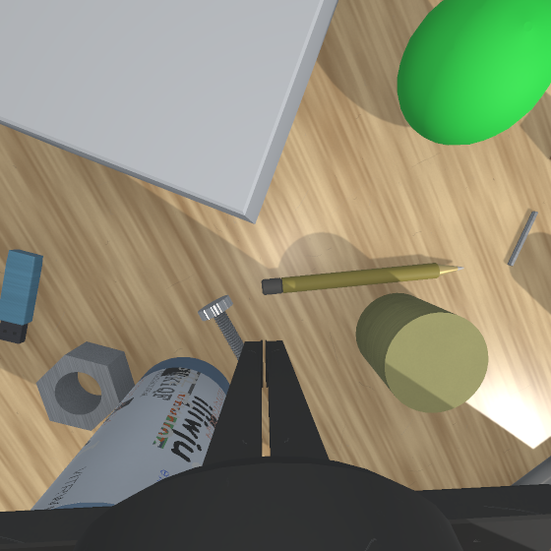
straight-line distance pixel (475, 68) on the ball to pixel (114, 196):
17.6 centimetres
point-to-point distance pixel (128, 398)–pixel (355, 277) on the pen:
13 centimetres
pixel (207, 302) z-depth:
18.2 centimetres
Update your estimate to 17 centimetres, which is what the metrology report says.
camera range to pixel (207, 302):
17 centimetres
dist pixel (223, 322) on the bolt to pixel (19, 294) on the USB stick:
10.5 centimetres
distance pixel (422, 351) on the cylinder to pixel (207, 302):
10.8 centimetres
